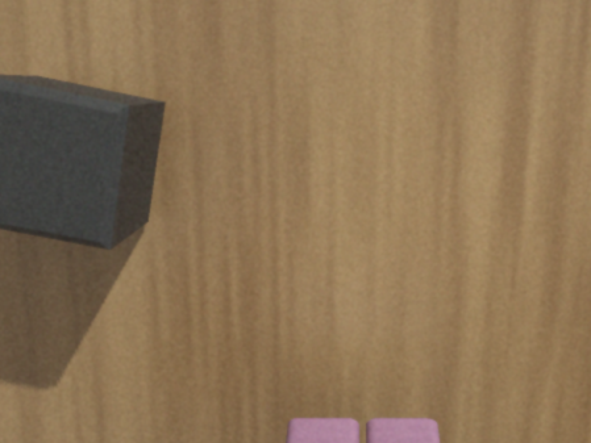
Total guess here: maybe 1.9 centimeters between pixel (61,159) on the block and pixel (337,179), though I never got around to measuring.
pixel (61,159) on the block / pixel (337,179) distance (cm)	3.9
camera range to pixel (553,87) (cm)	8.7
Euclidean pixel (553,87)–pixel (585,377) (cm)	4.8
